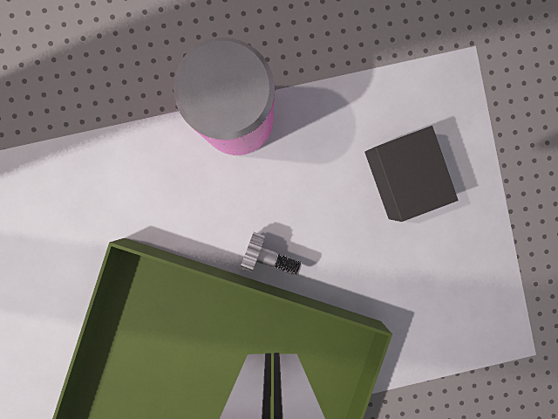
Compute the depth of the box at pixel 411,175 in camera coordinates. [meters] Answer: 0.334 meters
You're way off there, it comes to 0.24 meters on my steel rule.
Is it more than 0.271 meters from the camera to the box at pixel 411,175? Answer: no
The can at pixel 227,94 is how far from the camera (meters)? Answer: 0.184 meters
